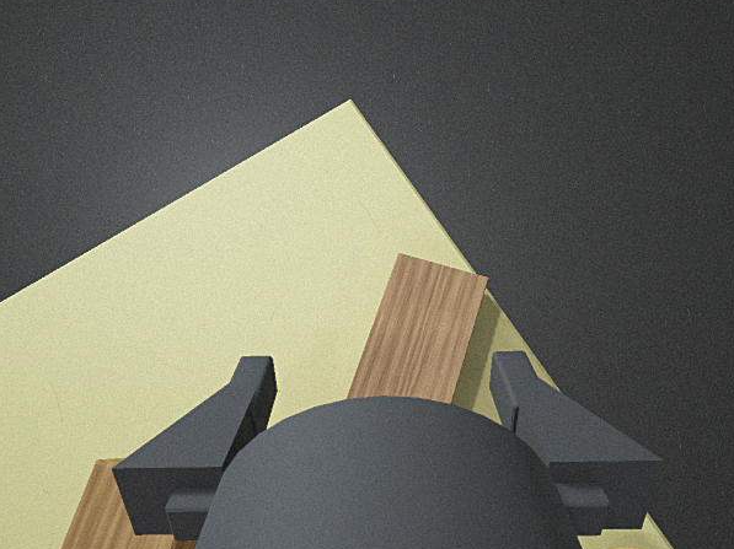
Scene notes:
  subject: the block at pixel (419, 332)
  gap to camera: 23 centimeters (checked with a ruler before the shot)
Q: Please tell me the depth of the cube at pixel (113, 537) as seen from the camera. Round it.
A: 20 centimeters
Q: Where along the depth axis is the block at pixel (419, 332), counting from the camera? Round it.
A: 23 centimeters
